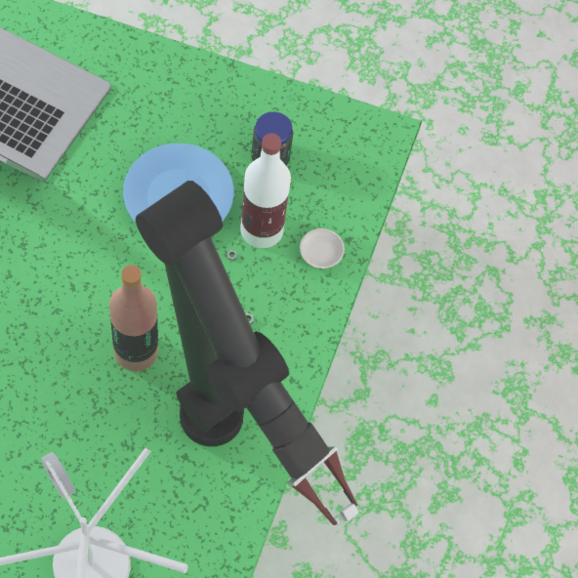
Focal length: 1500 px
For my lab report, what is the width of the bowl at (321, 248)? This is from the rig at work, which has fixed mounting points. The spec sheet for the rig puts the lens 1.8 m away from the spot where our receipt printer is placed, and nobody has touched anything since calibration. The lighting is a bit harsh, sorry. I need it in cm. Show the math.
Distance from the camera ≈ 263.1 cm
Opposite edges: (307, 262), (336, 233)
Size in the image = √((336 − 307)² + (262 − 233)²) = 41 px
Real size = distance from the camera × size in the image / focal length = 263.1 × 41 / 1500 = 7.2 cm
